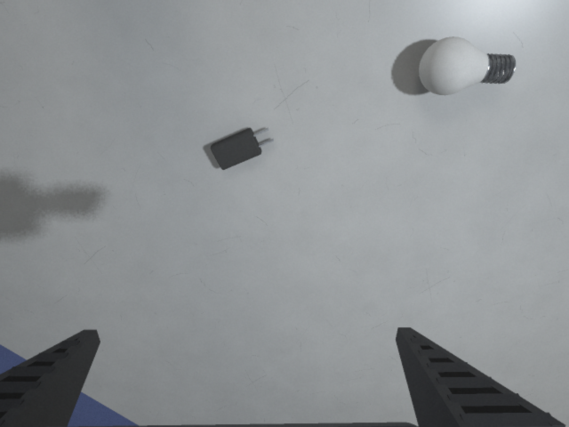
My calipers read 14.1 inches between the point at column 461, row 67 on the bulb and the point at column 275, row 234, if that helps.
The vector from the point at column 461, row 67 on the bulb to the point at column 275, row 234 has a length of 14.1 inches.
